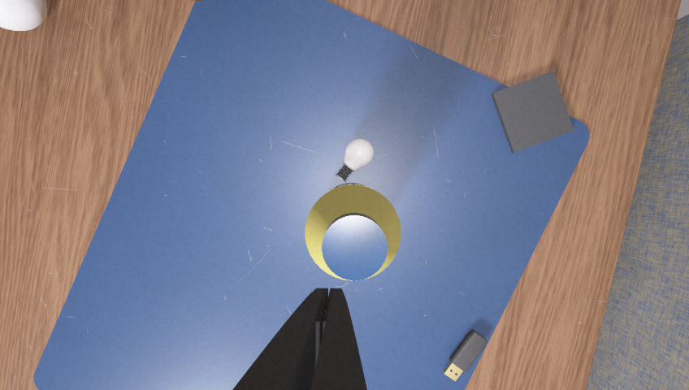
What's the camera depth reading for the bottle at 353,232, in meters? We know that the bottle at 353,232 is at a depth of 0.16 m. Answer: 0.16
